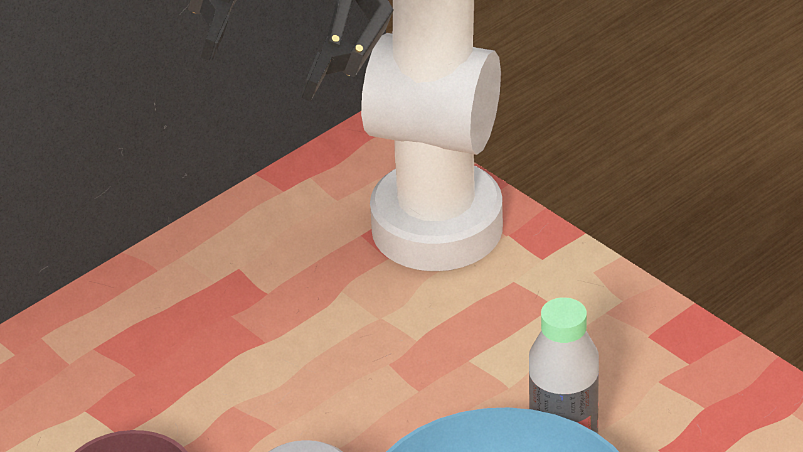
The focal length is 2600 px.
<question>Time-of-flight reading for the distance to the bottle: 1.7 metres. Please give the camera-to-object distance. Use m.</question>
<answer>1.7 metres</answer>
